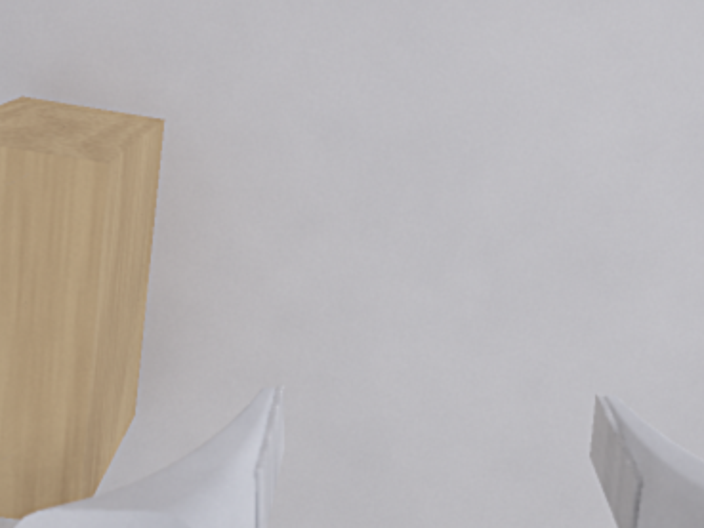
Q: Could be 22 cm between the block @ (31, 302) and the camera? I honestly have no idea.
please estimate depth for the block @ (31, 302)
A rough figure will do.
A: Maybe 25 cm.
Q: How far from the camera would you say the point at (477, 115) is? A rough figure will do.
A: I'd say 30 cm.
